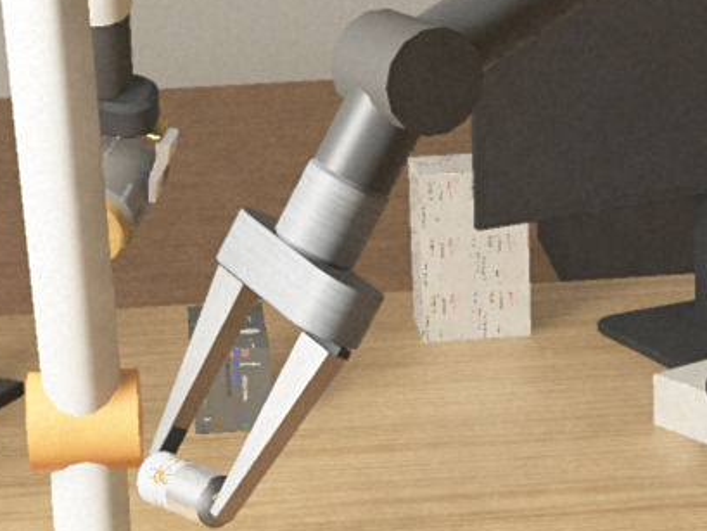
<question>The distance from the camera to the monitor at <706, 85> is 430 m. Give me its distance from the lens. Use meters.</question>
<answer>Roughly 2.62 m. The 430 m figure must have the wrong number or unit.</answer>
